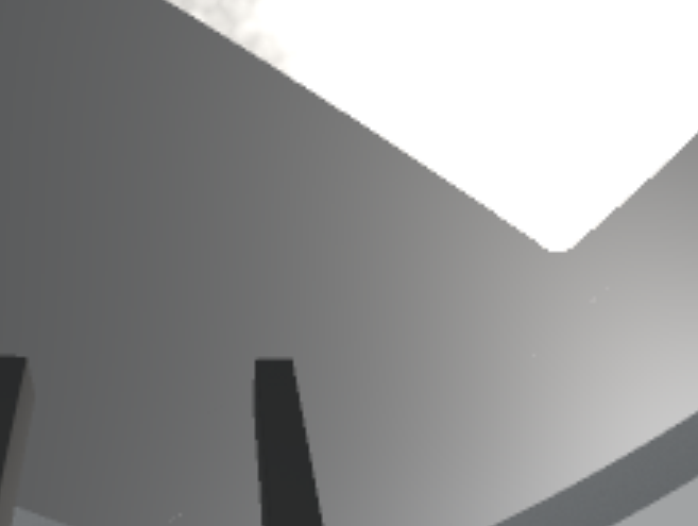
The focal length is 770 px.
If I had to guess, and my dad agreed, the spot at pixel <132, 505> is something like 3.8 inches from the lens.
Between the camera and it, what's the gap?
around 18.2 inches
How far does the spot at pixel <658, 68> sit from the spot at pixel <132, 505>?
around 15.3 inches
